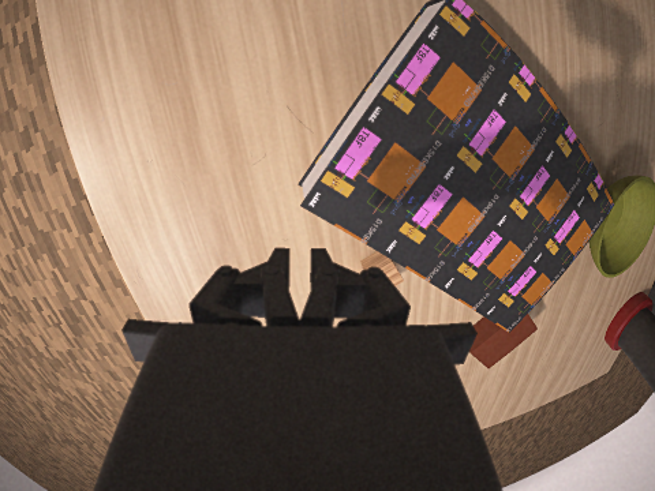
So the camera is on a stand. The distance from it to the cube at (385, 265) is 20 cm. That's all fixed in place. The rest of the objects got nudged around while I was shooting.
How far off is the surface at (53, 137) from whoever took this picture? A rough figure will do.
approx. 73 cm
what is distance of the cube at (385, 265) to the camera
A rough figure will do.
20 cm
